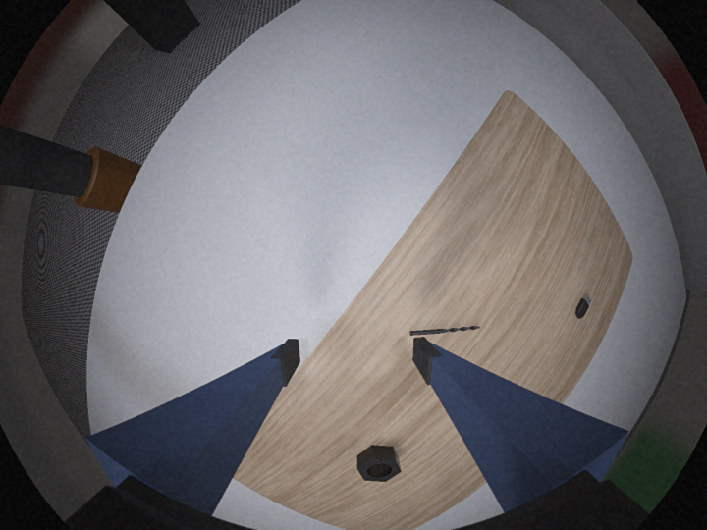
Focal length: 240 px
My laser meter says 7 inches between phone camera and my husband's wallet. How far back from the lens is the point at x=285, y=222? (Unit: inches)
7.3 inches
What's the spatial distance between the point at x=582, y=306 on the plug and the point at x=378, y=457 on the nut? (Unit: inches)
10.3 inches
